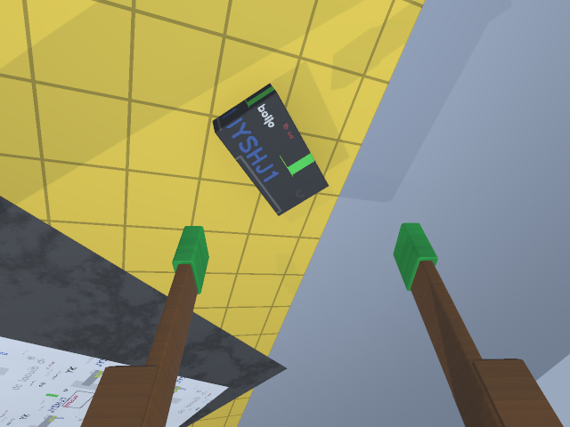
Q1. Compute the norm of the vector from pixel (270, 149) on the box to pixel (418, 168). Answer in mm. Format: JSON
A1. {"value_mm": 1432}

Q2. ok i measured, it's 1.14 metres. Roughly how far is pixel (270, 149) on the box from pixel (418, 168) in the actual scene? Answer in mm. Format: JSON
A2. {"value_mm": 1140}

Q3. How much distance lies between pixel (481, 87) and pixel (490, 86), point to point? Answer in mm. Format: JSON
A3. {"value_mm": 34}

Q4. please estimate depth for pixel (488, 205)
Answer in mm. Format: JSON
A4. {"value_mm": 1420}

